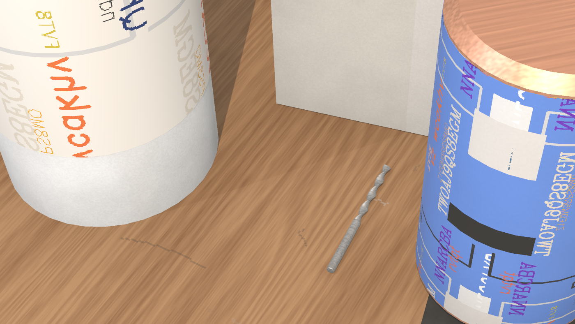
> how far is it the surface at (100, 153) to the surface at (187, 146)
4 centimeters.
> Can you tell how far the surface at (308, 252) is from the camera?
37 centimeters.
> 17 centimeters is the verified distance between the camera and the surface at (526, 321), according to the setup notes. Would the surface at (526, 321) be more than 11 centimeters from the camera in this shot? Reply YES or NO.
YES.
